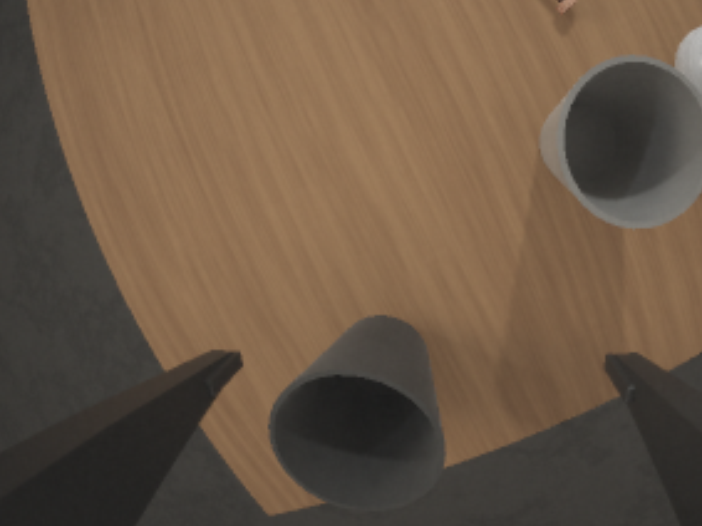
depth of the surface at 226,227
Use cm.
32 cm
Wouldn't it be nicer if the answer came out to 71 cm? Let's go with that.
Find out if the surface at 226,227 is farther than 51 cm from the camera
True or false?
false
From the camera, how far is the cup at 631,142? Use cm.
23 cm
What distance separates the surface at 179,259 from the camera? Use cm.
34 cm
